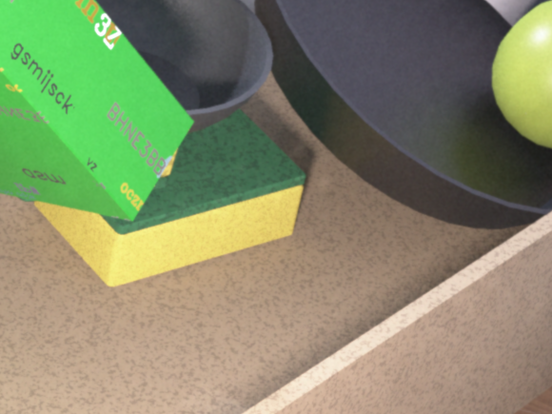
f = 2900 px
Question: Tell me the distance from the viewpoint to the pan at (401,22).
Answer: 1.49 m

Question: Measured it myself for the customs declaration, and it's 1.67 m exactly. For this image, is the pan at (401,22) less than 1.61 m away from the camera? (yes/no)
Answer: No

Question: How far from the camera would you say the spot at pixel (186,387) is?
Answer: 1.49 m

